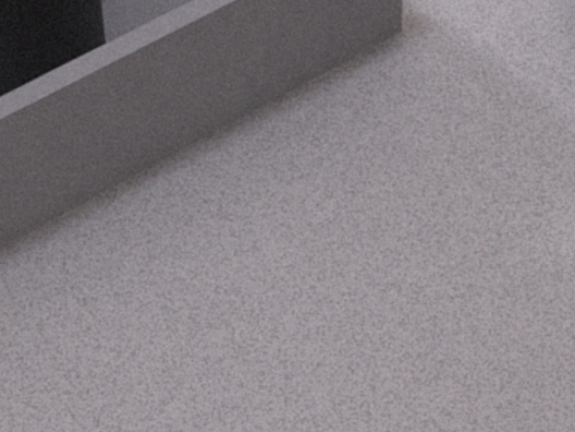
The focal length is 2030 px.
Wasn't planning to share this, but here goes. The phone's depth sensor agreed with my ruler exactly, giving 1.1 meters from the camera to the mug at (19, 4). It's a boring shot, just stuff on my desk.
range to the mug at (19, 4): 1.1 meters.
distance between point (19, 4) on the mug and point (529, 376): 0.34 meters.
